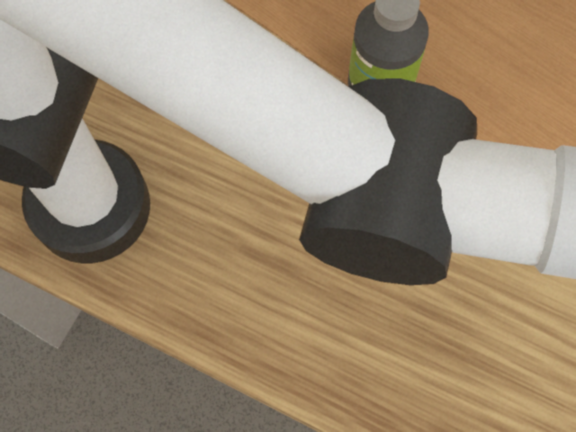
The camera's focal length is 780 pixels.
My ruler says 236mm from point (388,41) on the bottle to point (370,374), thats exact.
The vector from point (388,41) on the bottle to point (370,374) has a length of 236mm.
